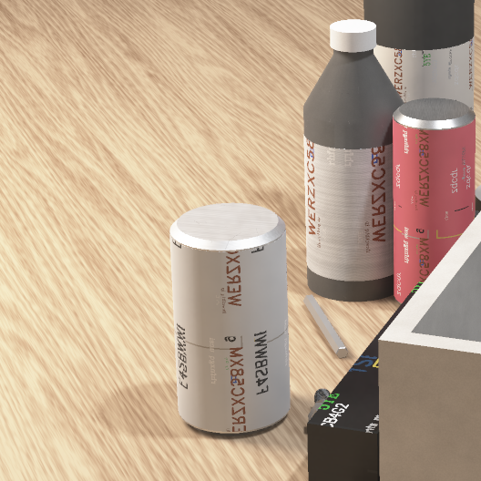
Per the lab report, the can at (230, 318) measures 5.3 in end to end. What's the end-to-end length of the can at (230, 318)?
5.3 in end to end.
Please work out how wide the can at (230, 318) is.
2.6 in
